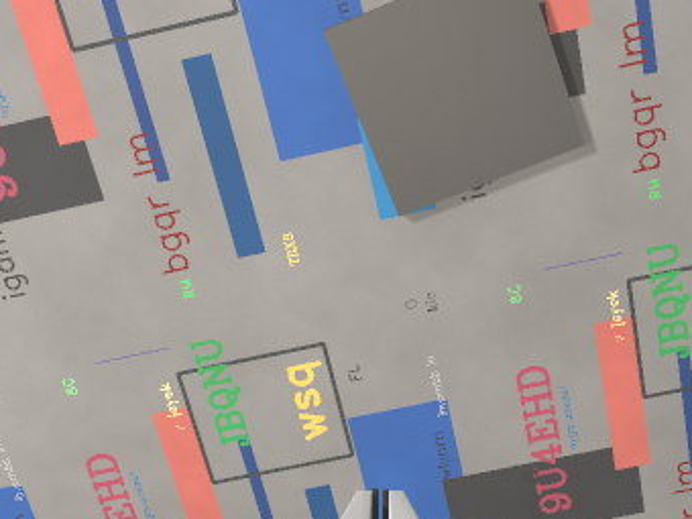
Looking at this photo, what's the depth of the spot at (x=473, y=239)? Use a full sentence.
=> The spot at (x=473, y=239) sits 349 mm from the camera.
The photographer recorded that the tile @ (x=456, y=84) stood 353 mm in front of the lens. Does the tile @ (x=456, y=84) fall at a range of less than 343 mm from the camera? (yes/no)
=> no
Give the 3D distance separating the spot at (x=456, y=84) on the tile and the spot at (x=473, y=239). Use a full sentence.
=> The vector from the spot at (x=456, y=84) on the tile to the spot at (x=473, y=239) has a length of 71 mm.
